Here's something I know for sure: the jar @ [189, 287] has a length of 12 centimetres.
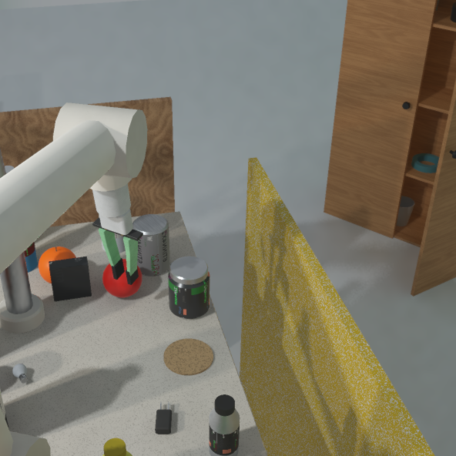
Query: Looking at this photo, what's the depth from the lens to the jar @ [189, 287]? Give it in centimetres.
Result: The camera sees the jar @ [189, 287] at a depth of 134.1 cm.
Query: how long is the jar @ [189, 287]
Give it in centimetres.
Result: The true length of the jar @ [189, 287], not its pixel size, is 12 cm.
